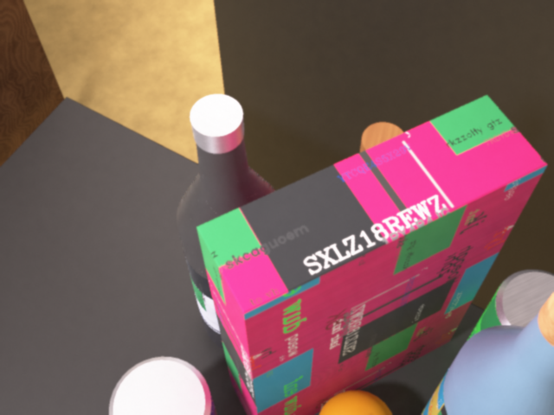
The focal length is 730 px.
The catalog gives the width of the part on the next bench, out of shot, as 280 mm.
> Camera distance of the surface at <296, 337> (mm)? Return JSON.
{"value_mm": 437}
